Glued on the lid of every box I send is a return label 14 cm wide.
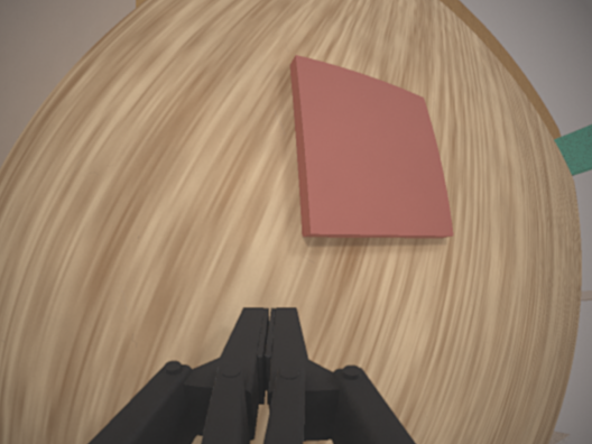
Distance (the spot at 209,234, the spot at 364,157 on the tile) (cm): 9
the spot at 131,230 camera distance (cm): 10
